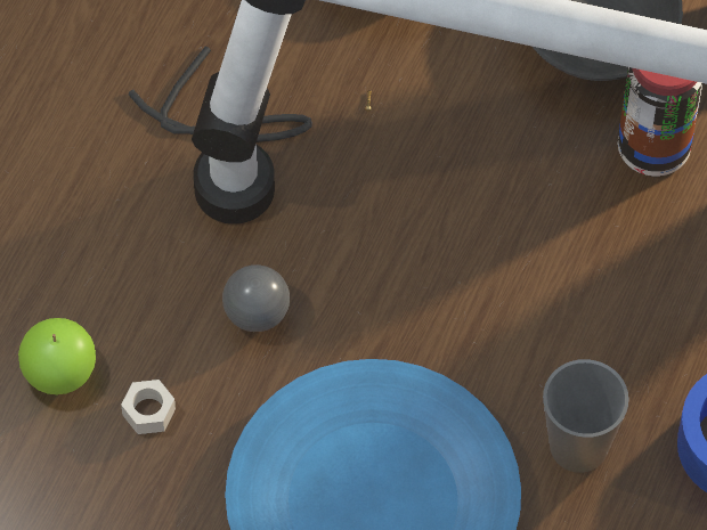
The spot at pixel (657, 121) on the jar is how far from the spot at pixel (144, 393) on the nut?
1.6 feet.
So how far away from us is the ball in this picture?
9.8 feet.
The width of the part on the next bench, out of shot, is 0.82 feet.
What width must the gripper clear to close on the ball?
0.2 feet.
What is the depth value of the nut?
9.8 feet.
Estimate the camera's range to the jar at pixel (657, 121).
9.9 feet.
